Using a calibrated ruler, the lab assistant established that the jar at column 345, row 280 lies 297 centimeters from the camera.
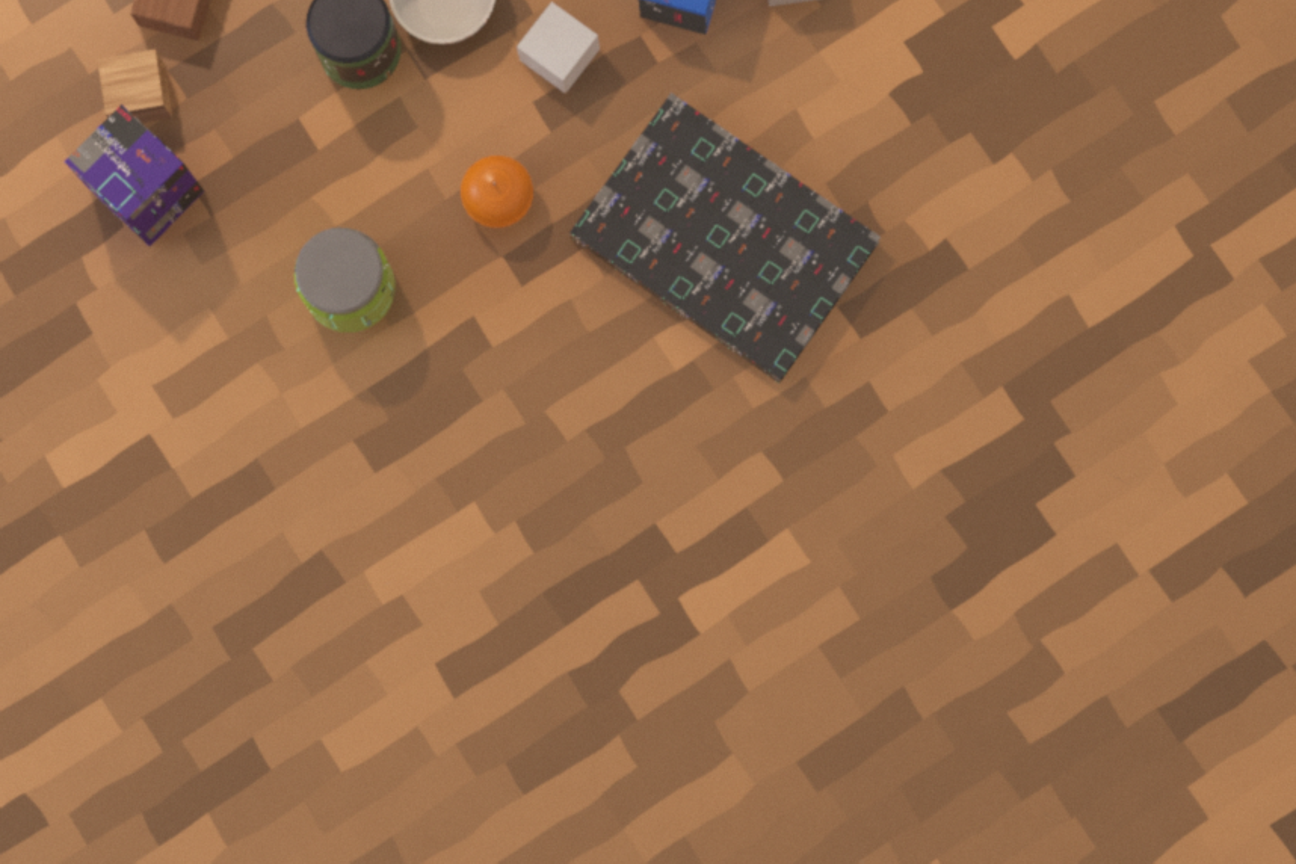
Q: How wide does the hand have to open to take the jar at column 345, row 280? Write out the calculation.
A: Depth = 297.0 cm (given)
Endpoints: (302, 301), (385, 259)
Size in pixels = sqrt((385 - 302)^2 + (301 - 259)^2) = 93 px
Focal length ≈ 3440 px
Physical size = depth * size in pixels / focal length = 297.0 * 93 / 3440 = 8.0 cm
